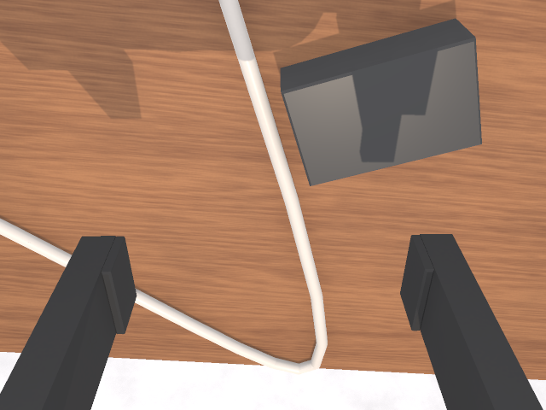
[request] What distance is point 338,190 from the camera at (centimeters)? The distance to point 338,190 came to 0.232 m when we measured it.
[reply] 23.2 cm.
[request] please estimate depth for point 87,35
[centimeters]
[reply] 19.1 cm.
